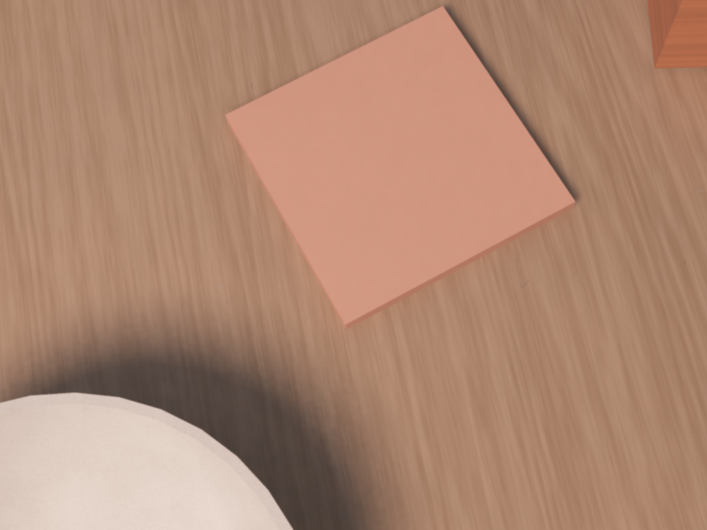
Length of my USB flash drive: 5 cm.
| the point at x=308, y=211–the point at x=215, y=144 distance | 4 cm |
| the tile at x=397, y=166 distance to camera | 38 cm |
